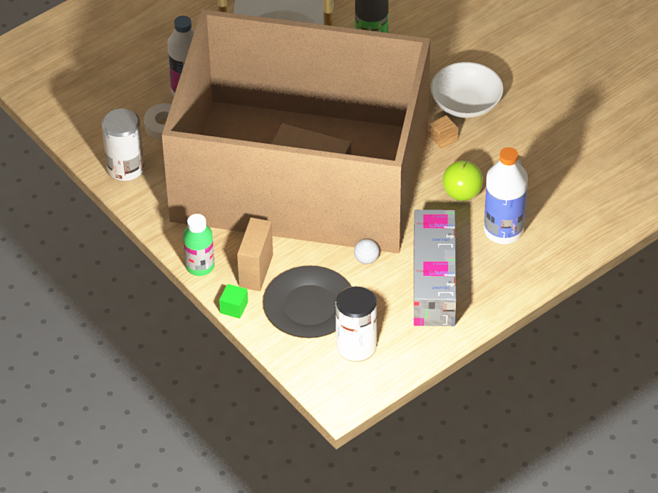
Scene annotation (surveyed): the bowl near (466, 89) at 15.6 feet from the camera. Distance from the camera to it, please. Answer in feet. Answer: According to the information above, 15.6 feet.
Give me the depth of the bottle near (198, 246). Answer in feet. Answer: That's 14.5 feet.
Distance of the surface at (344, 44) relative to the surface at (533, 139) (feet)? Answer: Straight line: 1.4 feet.
